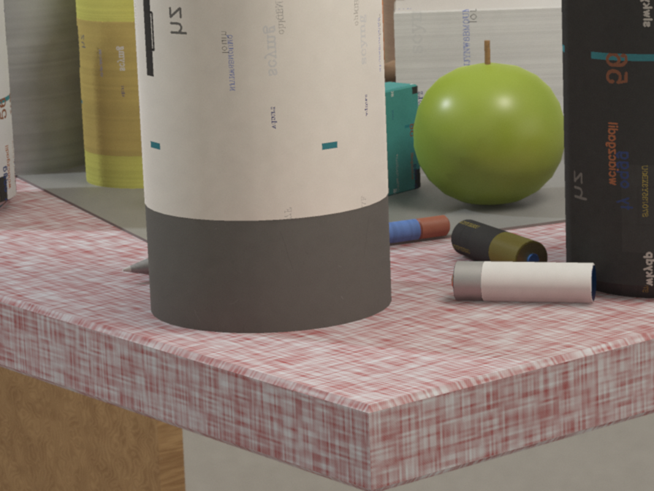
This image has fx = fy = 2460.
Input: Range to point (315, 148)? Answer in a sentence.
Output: Point (315, 148) is at a depth of 84.5 centimetres.
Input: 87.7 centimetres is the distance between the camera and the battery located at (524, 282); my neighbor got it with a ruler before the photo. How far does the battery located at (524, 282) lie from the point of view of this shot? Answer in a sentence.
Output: Relative to the camera, the battery located at (524, 282) sits at a depth of 87.7 centimetres.
